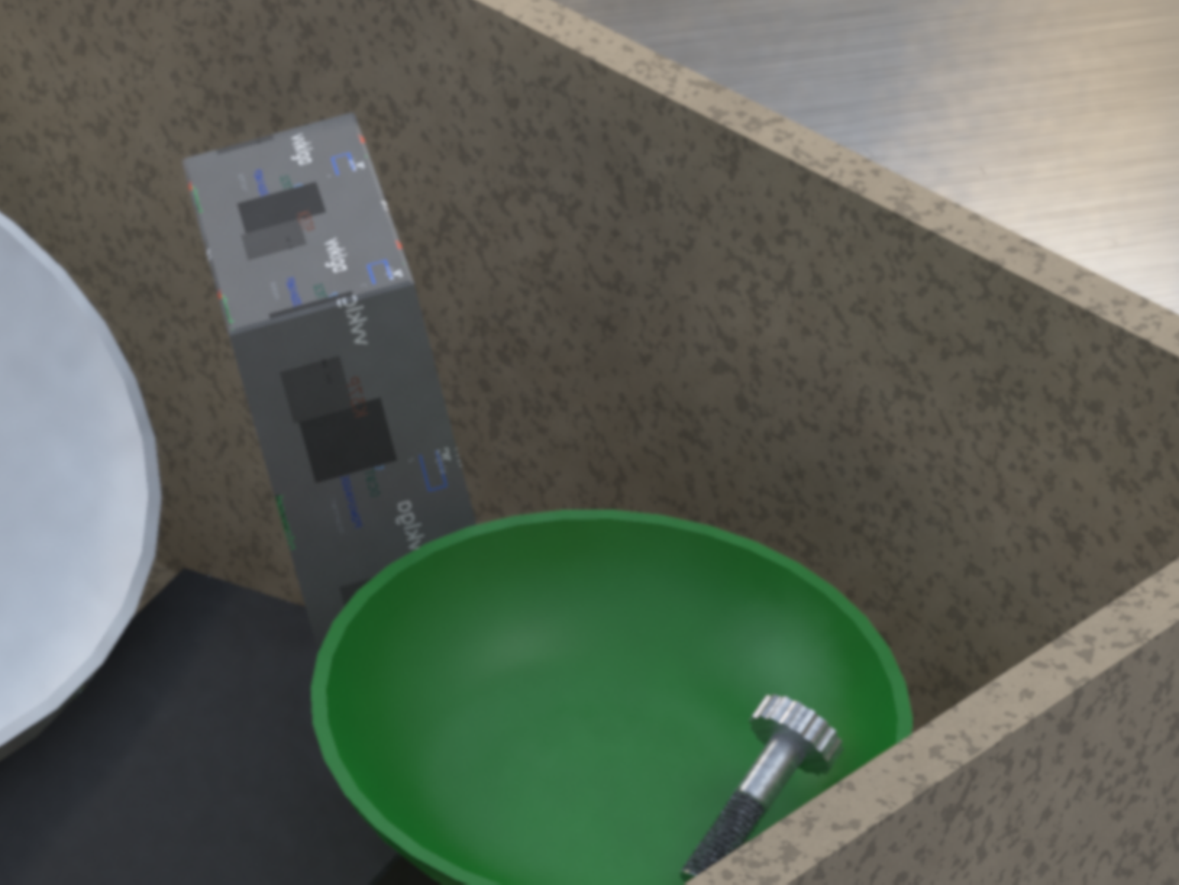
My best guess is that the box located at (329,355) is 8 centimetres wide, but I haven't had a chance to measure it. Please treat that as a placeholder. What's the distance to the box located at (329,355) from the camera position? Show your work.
Physical size ≈ 3.9 cm
Edges: (249, 404), (431, 353)
Size in pixels = sqrt((431 - 249)^2 + (404 - 353)^2) = 189 px
Focal length ≈ 4860 px
Distance from the camera = focal length * physical size / size in pixels = 4860 * 3.9 / 189 = 100.3 cm
